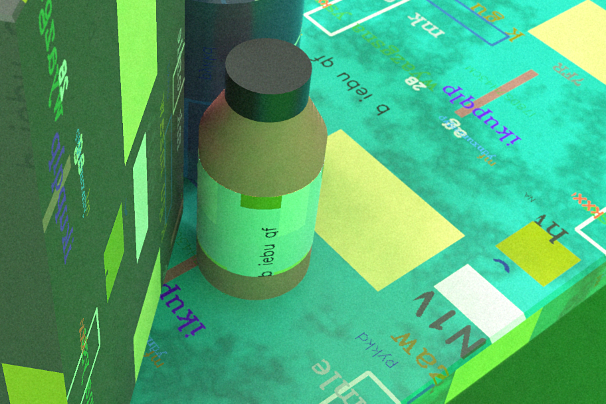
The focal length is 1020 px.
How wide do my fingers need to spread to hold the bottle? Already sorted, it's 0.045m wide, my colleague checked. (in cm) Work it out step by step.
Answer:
Physical size = 4.5 cm, as given
Answer: 4.5 cm
